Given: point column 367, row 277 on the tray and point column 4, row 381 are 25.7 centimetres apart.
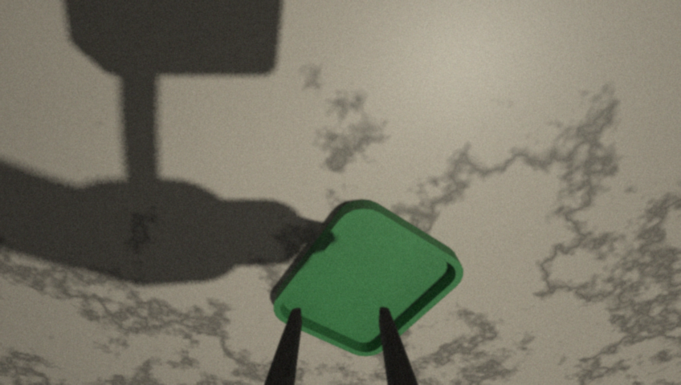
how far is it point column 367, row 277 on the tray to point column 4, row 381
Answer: 25.7 centimetres
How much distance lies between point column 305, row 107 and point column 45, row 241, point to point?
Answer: about 14.7 centimetres
